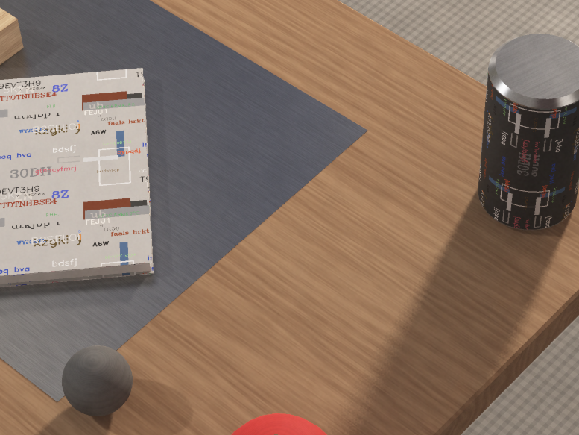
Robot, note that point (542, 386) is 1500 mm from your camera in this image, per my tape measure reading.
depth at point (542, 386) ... 1500 mm
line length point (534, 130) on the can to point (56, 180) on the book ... 254 mm
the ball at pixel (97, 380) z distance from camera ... 763 mm
